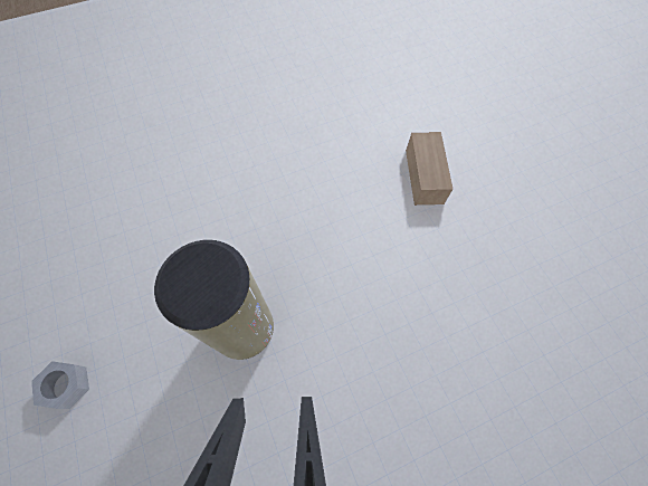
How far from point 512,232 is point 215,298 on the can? The distance is about 12 inches.
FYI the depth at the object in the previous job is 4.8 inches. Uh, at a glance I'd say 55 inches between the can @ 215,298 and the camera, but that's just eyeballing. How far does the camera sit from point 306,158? Roughly 16 inches.
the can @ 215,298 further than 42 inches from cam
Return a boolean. False
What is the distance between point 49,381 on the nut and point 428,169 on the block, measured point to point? Estimated: 15 inches.
